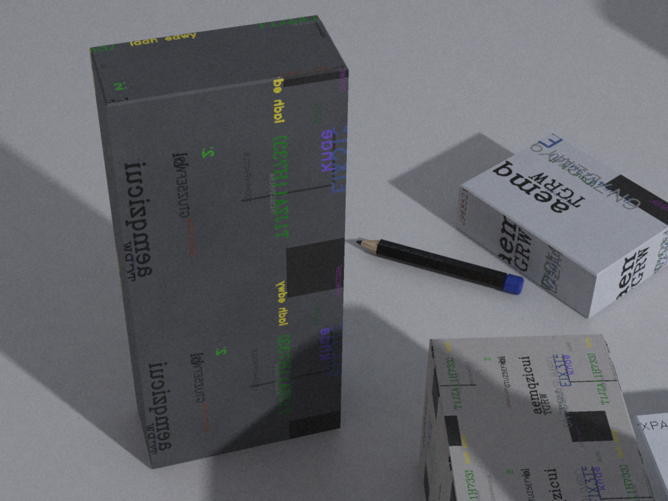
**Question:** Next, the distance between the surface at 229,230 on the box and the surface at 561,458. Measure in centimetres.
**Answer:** 14.3

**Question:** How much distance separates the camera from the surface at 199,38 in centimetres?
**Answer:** 44

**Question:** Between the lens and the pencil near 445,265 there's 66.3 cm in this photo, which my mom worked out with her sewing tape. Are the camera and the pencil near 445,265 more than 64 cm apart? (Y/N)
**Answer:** Y

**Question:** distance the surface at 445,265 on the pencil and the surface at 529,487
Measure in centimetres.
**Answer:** 21.4

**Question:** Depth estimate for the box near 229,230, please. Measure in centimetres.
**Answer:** 49.1

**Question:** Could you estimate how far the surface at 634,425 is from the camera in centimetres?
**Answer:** 55.7

